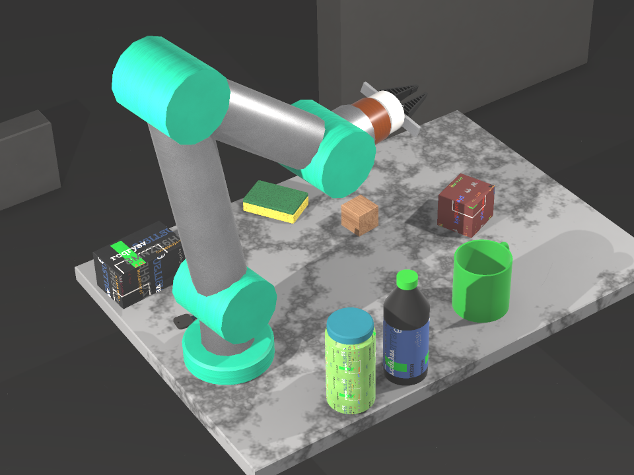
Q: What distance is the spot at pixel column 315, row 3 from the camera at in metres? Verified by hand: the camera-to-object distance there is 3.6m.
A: 3.6m.
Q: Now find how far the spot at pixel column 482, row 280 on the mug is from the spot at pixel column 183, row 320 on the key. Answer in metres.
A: Around 0.34m.
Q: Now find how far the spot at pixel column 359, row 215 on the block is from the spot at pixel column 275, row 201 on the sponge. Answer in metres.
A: Around 0.11m.
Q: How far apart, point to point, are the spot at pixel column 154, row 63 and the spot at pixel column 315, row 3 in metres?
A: Around 2.24m.
